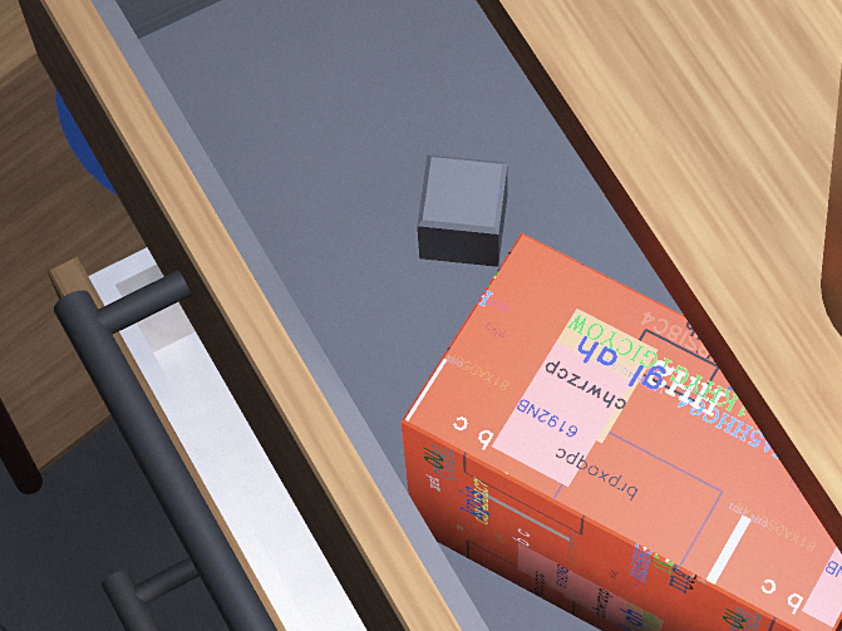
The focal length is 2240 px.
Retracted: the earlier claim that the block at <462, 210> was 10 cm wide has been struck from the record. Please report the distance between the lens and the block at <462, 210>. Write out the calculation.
Actual size ≈ 2.5 cm
Edge pixels: (420, 206), (505, 215)
Size in pixels = sqrt((505 - 420)^2 + (215 - 206)^2) = 85 px
Depth = focal length * actual size / size in pixels = 2240 * 2.5 / 85 = 65.9 cm
